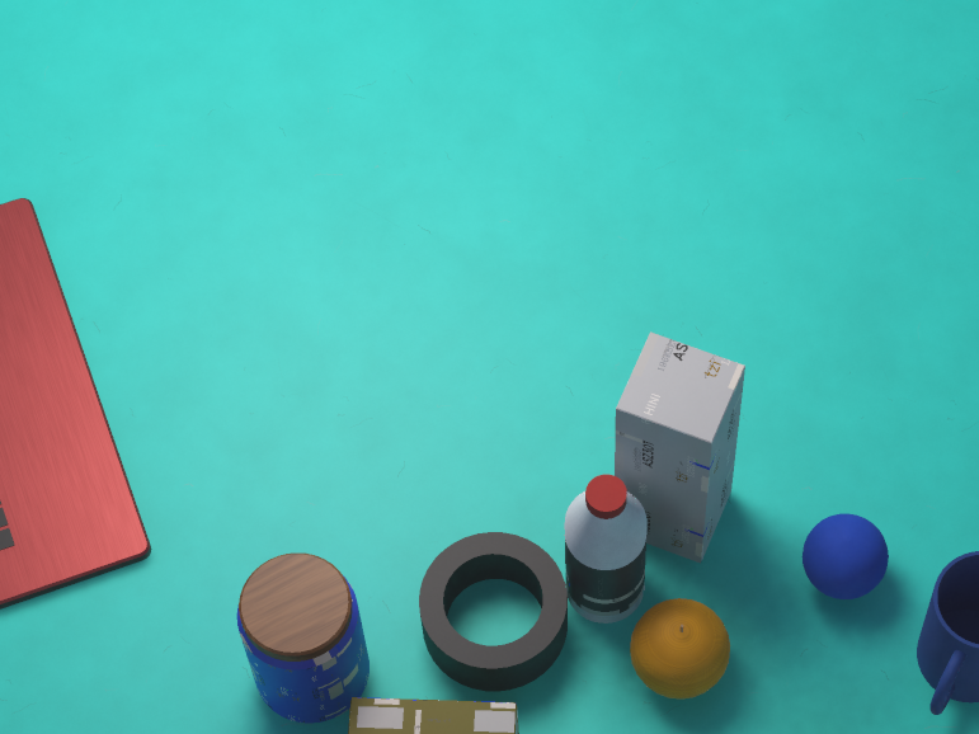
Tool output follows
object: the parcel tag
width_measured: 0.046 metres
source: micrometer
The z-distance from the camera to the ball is 2 metres.
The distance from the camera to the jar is 1.9 metres.
